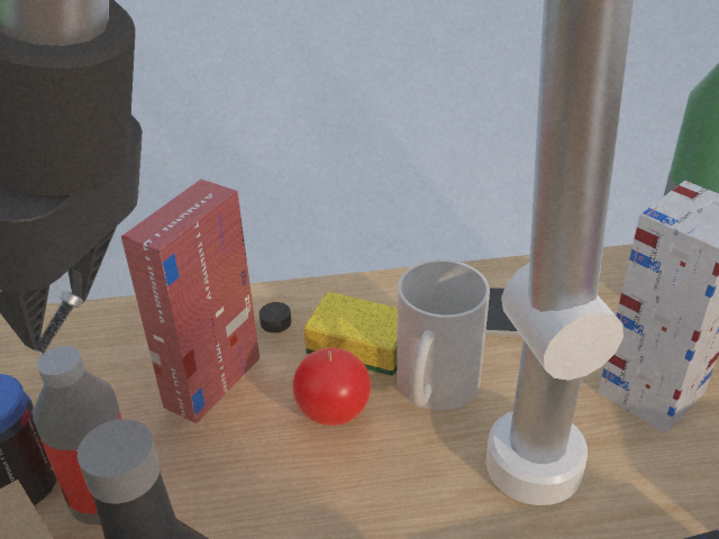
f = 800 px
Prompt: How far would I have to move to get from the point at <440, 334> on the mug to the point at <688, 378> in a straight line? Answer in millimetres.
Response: About 211 mm

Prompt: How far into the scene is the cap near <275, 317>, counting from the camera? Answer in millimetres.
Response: About 822 mm

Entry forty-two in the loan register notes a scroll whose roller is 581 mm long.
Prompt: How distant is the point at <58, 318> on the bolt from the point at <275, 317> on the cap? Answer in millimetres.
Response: About 382 mm

